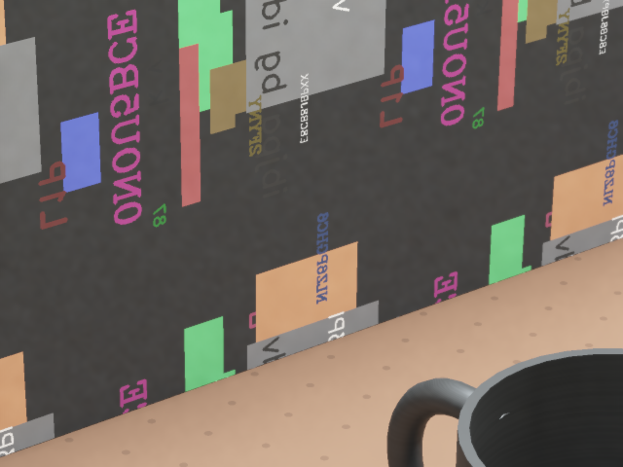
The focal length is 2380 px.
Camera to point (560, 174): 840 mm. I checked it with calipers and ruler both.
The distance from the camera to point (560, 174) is 840 mm.
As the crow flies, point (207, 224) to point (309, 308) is 59 mm.
